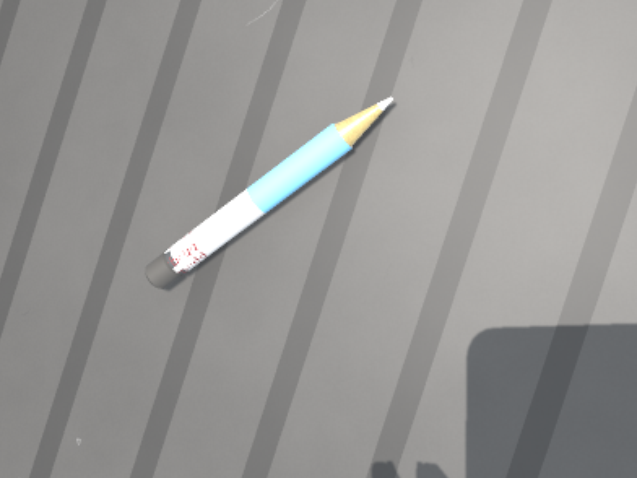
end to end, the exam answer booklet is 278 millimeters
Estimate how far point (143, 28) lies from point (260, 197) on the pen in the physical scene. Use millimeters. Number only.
75
